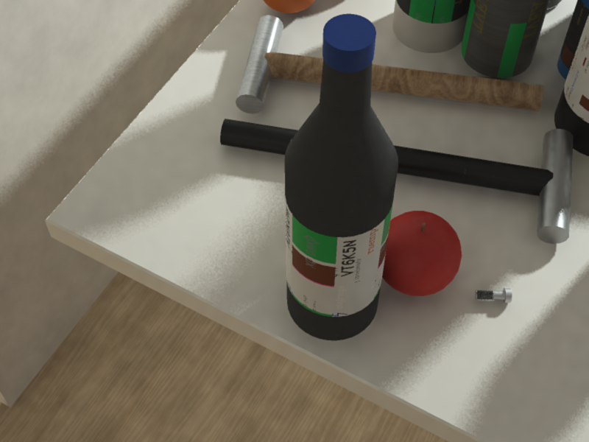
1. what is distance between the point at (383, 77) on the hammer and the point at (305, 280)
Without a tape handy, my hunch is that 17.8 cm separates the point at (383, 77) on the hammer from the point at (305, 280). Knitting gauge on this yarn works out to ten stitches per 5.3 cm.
28 cm
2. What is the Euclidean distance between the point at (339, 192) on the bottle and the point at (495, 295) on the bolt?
23.3 cm
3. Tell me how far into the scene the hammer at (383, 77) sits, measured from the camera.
87.5 cm
